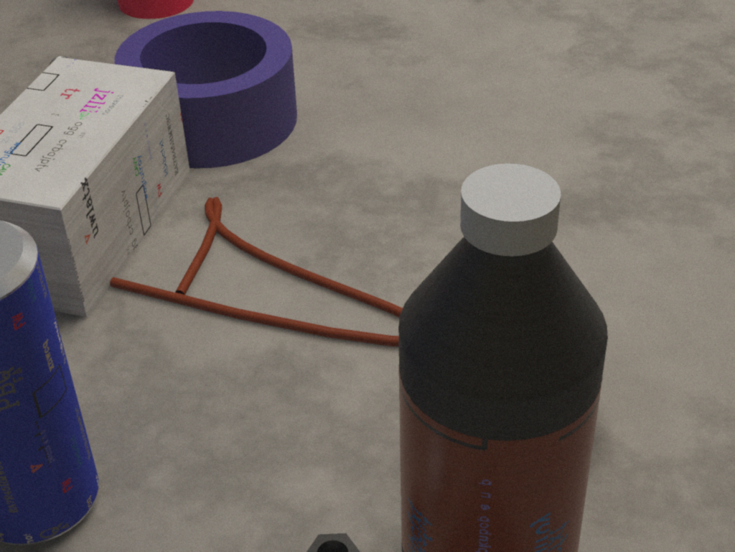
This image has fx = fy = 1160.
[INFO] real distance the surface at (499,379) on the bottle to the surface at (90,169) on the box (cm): 28.5
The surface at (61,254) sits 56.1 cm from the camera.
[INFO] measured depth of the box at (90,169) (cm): 56.6
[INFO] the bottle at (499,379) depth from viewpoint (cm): 35.8
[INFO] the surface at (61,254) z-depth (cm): 56.1
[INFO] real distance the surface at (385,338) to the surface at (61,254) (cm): 16.2
